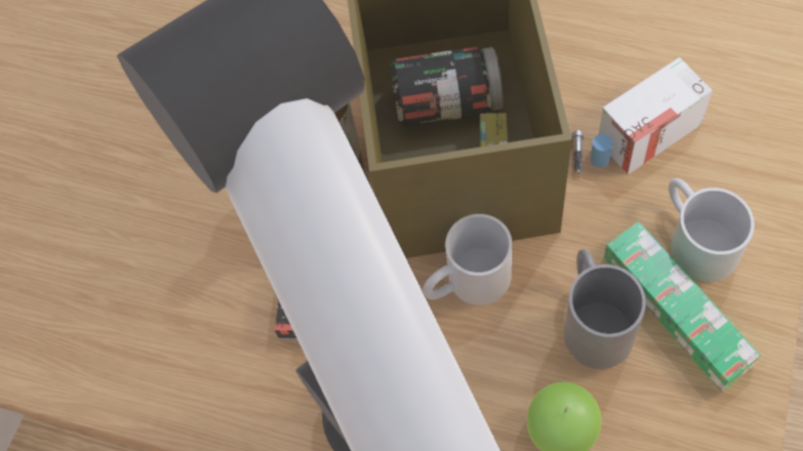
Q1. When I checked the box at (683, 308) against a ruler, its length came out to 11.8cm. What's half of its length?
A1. 5.9cm

